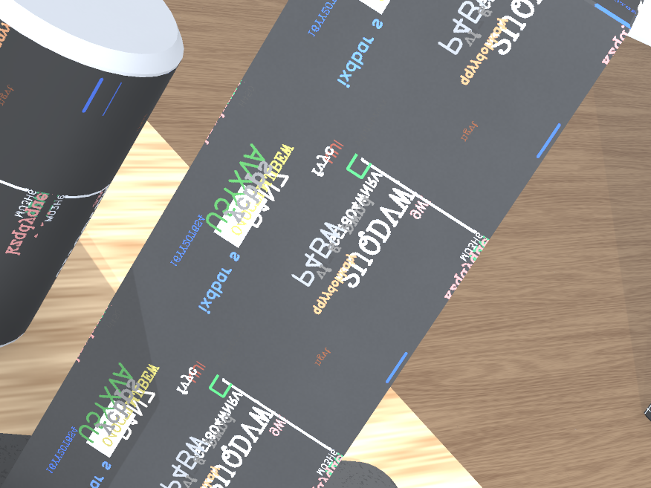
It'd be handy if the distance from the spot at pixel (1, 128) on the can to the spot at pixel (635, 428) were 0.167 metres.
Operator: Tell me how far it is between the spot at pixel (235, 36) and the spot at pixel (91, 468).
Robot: Just about 2.852 metres.
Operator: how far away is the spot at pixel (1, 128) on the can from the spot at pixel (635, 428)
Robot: Around 2.483 metres, point to point.
